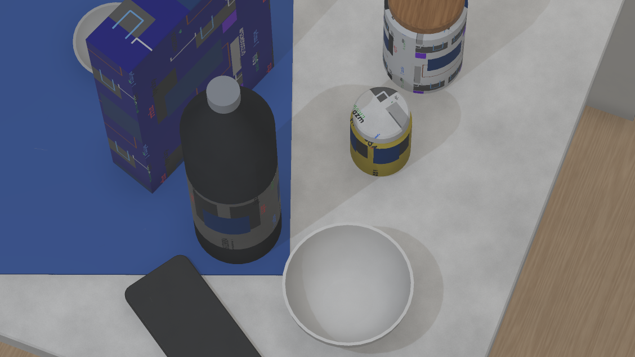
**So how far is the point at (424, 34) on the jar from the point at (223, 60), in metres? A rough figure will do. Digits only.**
0.2

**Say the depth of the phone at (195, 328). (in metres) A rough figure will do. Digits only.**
2.4

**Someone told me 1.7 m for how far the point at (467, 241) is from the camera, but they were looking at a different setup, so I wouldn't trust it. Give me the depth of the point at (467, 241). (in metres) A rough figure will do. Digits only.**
2.4

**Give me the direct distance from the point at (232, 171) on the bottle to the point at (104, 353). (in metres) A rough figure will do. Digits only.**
0.3

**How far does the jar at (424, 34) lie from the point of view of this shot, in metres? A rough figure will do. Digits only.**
2.4

